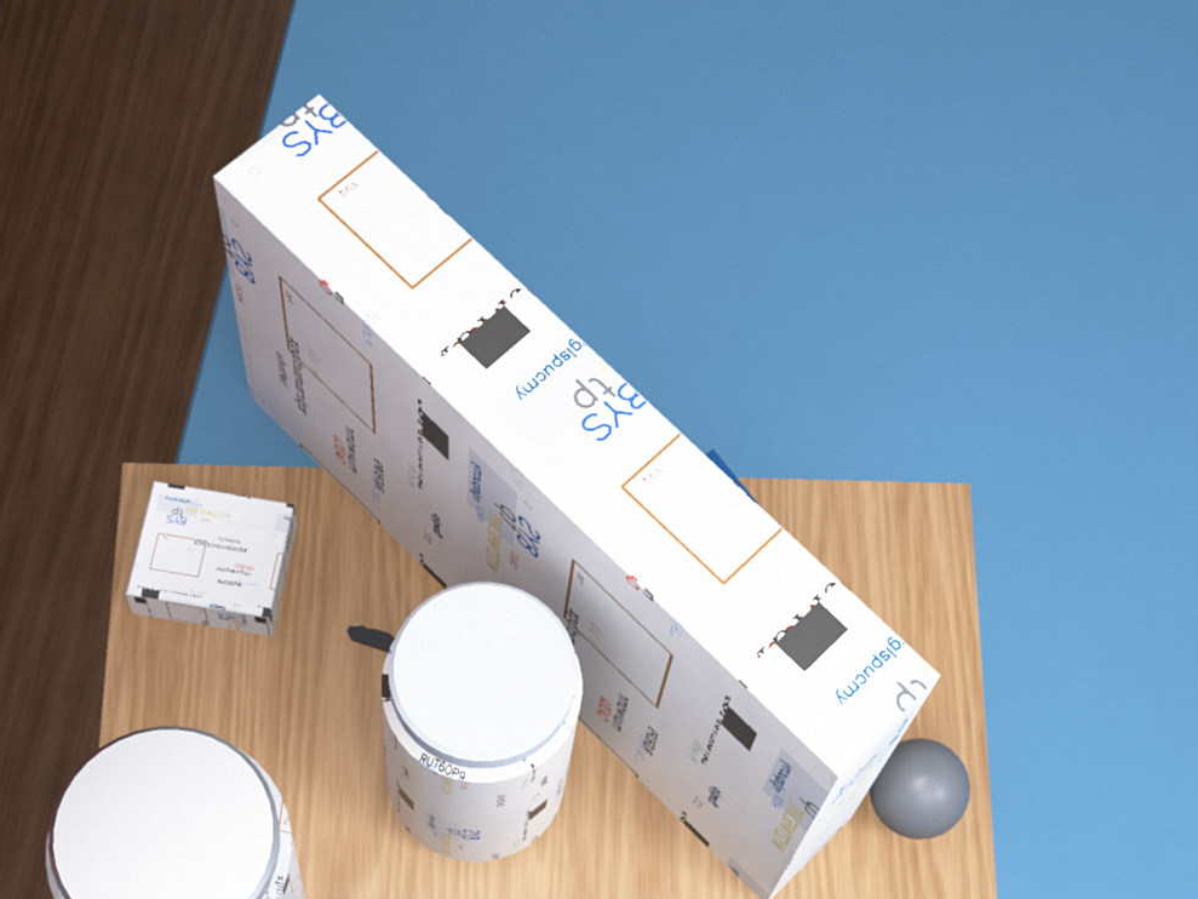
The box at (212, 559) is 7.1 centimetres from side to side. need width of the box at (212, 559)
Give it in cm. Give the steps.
Actual span ~ 7.1 cm (given)
Answer: 7.1 cm
